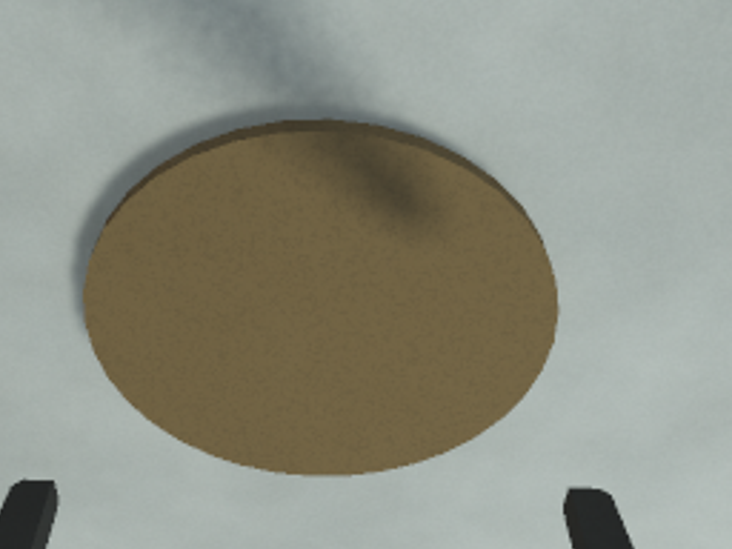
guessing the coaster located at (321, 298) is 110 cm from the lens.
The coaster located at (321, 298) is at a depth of 16.6 cm.
